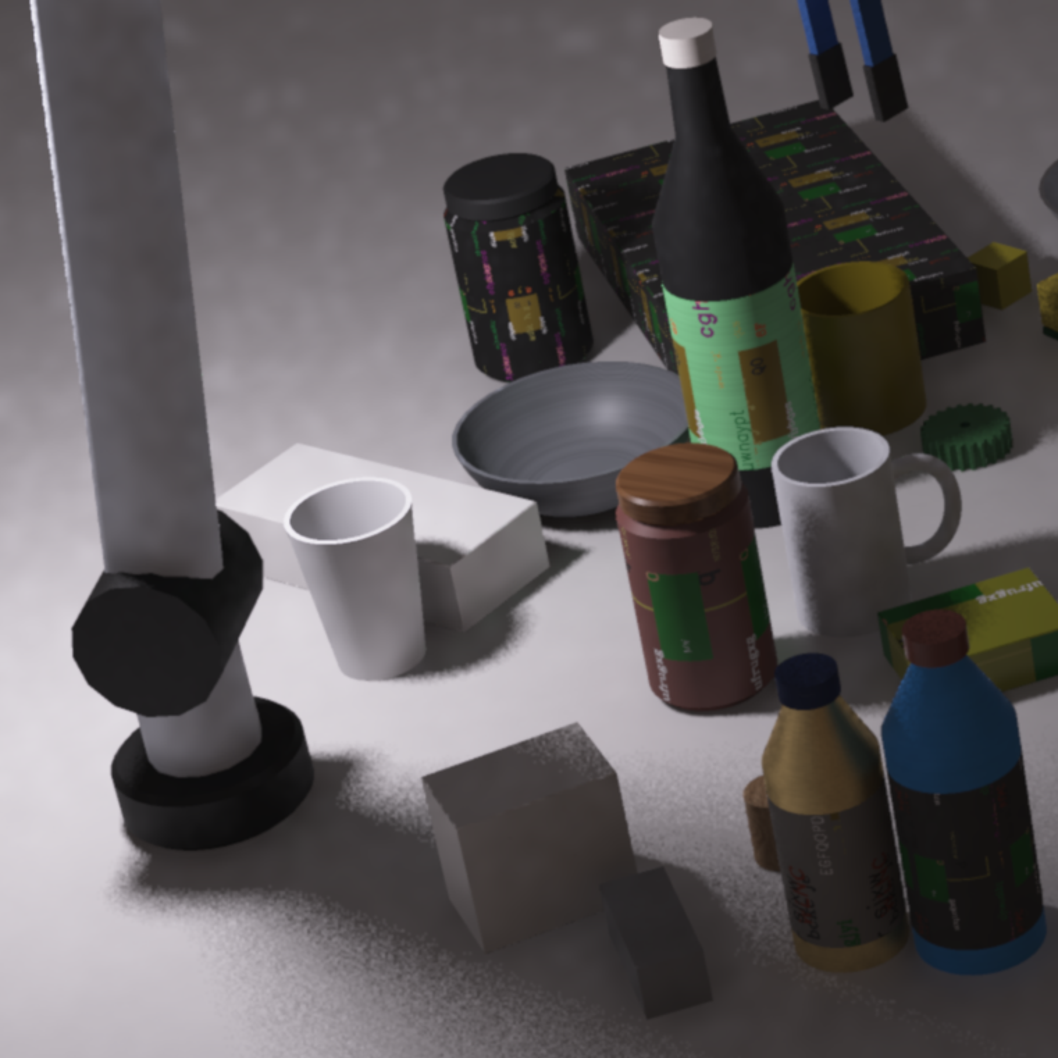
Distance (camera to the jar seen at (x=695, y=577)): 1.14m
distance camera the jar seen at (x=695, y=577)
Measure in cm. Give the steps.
Distance from the camera ~ 114.0 cm (your figure)
Answer: 114.0 cm
